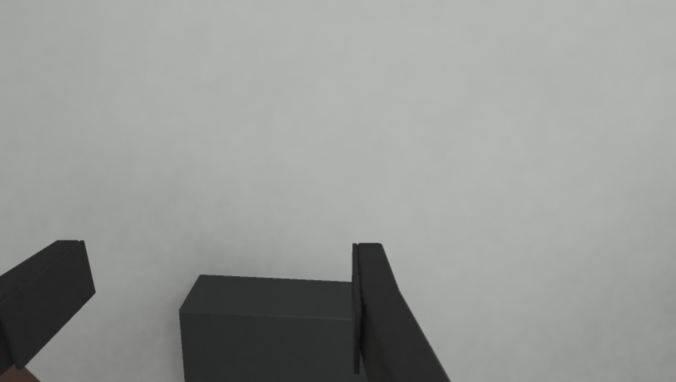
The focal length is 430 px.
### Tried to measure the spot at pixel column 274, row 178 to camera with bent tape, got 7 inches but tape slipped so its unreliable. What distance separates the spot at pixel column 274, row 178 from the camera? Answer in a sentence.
The depth of the spot at pixel column 274, row 178 is 10 inches.

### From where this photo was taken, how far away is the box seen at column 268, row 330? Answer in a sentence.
Along the camera's viewing axis, the box seen at column 268, row 330 is 9 inches out.

